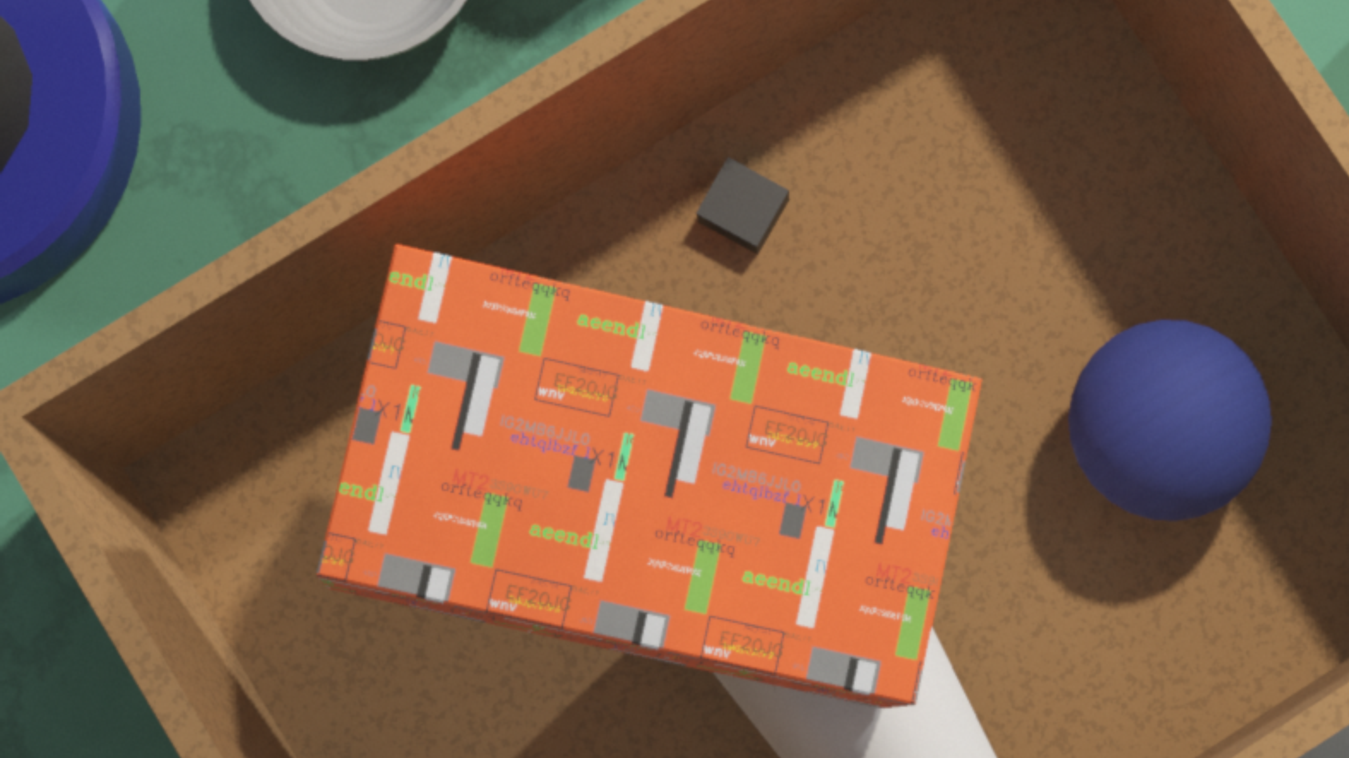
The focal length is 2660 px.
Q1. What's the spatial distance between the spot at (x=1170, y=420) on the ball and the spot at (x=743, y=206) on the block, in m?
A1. Around 0.169 m, point to point.

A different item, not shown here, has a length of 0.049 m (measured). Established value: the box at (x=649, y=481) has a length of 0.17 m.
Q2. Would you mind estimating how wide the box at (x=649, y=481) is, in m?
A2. 0.097 m wide.

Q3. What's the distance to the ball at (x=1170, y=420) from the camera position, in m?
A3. That's 0.827 m.

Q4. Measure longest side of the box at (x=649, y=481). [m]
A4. 0.17 m end to end.

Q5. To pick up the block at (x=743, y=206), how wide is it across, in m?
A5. 0.025 m

